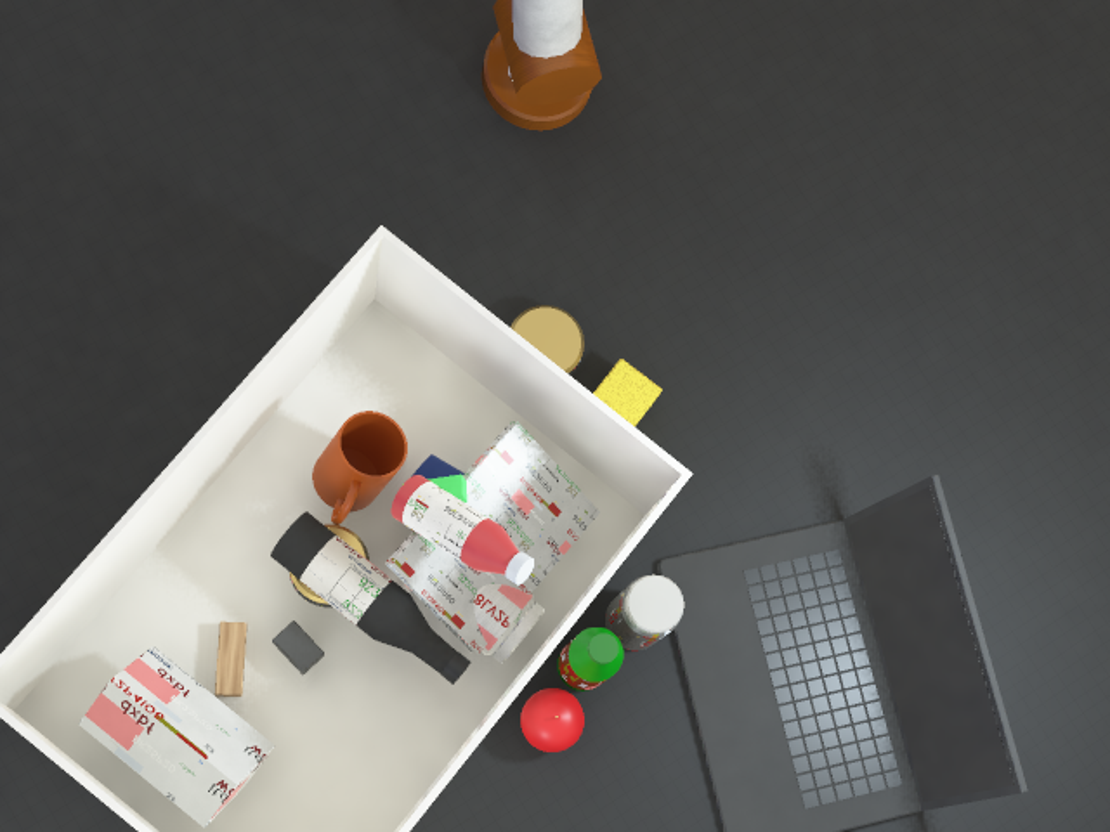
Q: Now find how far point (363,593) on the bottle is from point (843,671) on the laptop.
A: Just about 0.54 m.
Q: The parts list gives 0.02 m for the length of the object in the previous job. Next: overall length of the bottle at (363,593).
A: My estimate is 0.23 m.
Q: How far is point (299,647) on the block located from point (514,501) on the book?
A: 0.27 m
